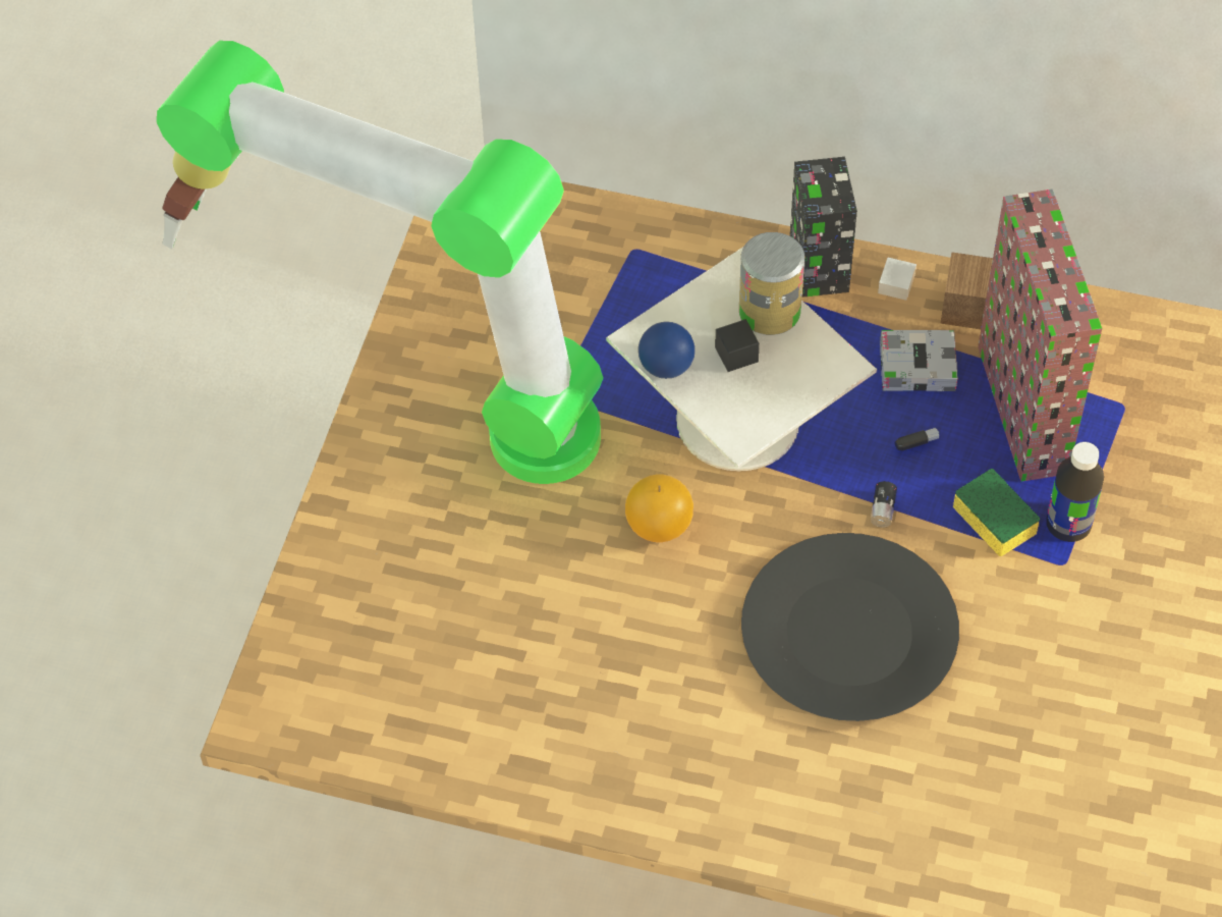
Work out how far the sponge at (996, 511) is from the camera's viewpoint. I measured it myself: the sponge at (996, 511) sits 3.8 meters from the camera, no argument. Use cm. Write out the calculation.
Distance from the camera ≈ 380.0 cm (given)
No estimate is needed, so the answer is 380.0 cm.
